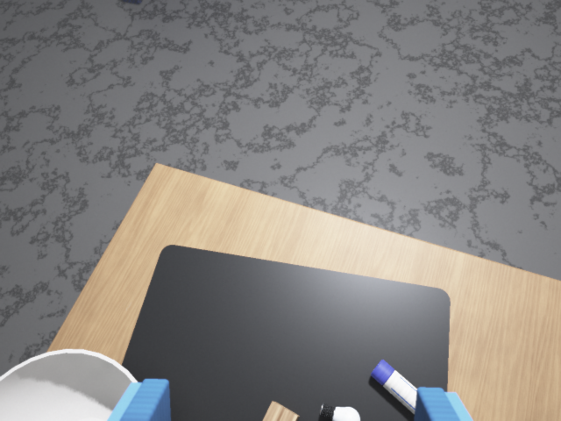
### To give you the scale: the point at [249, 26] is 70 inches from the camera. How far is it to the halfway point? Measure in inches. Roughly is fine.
35

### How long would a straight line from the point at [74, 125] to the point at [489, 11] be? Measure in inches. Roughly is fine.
68

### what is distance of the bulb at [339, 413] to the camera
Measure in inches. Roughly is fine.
16

